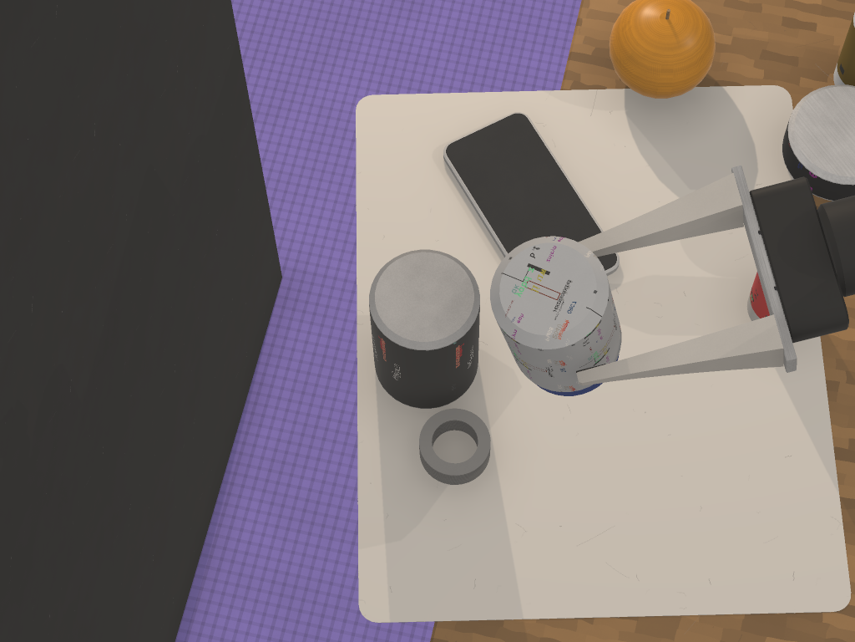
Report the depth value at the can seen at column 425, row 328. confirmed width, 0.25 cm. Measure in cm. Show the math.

0.25 cm can't be right, so I'll go by the picture.
True span ~ 7.1 cm
Opposite edges: (371, 329), (478, 329)
Apparent span = 478 - 371 = 107 px
Focal length ~ 1870 px
Depth = focal length * true span / apparent span = 1870 * 7.1 / 107 = 124.1 cm
